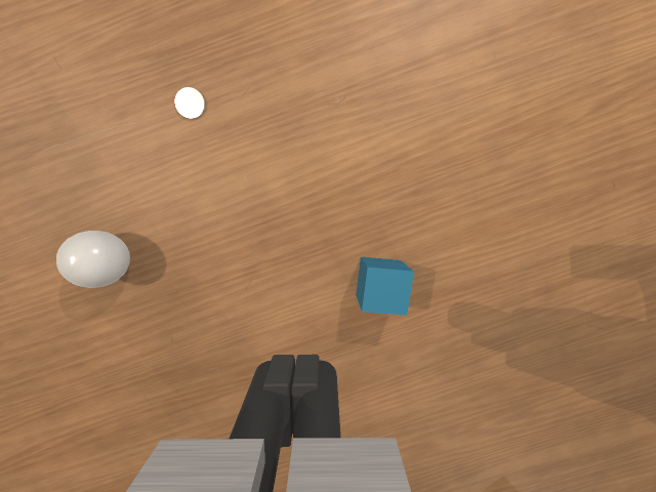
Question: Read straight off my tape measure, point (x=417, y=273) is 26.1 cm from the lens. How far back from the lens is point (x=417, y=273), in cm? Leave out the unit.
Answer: 26.1

